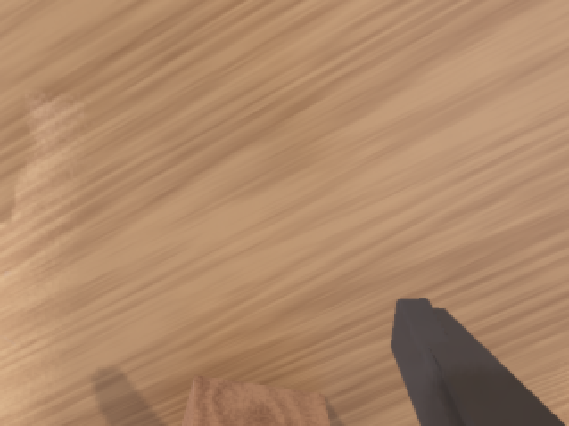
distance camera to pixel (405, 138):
13.5cm
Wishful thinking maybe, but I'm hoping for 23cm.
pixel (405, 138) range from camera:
13.5cm
